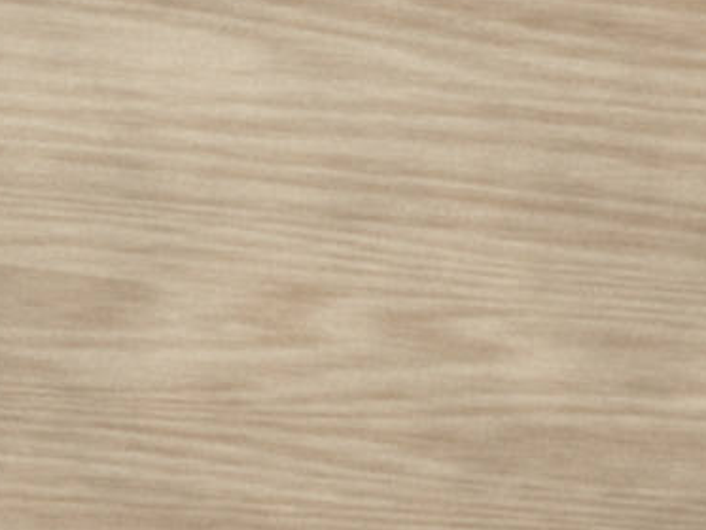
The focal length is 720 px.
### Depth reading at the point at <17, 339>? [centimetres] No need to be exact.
20 cm

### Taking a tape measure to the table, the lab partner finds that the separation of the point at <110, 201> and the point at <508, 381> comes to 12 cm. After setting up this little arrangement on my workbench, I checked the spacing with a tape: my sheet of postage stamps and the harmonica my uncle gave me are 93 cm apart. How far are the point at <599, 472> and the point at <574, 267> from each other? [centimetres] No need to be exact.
6 cm

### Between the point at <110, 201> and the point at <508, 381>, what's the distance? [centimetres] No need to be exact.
12 cm

